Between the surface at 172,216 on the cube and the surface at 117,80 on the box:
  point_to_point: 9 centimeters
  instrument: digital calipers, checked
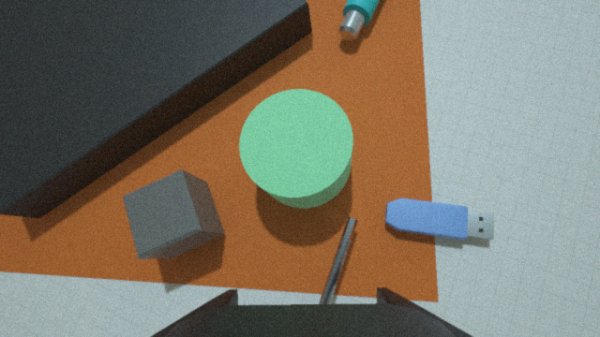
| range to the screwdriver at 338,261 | 14 centimeters |
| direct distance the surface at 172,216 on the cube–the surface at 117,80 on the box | 9 centimeters |
